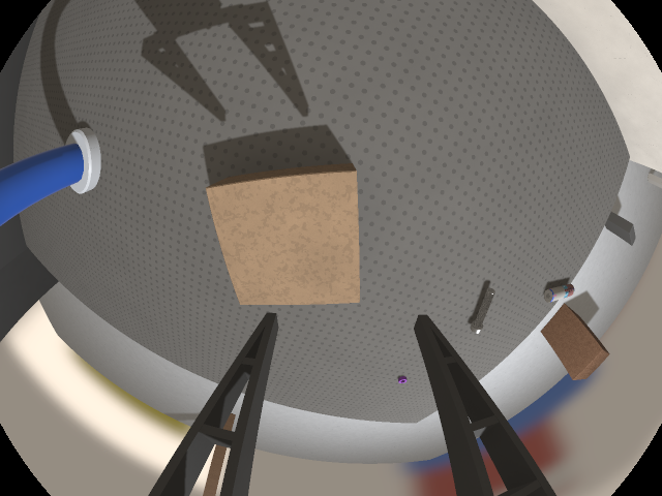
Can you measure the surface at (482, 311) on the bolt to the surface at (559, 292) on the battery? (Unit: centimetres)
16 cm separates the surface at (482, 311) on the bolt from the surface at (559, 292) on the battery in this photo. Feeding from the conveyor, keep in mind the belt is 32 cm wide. 16 cm
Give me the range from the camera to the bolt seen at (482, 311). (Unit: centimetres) About 25 cm
